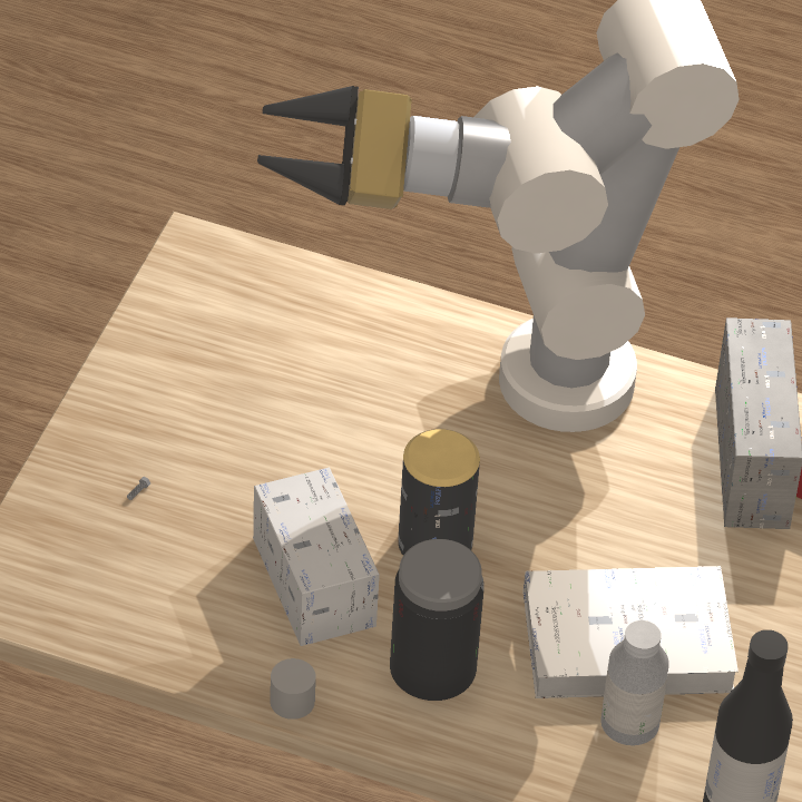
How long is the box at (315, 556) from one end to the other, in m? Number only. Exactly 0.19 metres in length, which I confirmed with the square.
0.19
